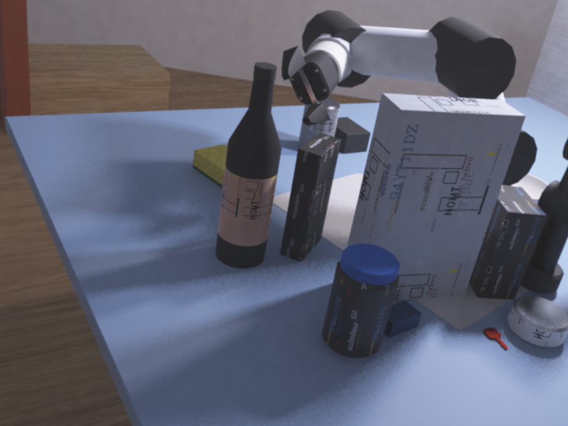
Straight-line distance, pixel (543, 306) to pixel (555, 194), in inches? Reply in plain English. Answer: ~6.9 inches
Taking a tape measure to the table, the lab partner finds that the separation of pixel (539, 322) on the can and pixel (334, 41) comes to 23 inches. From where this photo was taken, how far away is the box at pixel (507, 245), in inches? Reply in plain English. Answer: The camera is 38.9 inches from the box at pixel (507, 245).
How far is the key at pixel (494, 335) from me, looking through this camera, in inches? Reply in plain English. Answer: That's 37.4 inches.
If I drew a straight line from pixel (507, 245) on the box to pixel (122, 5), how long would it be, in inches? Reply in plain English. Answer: It comes to 135.1 inches.
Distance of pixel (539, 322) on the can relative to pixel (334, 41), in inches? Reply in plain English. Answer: 23 inches
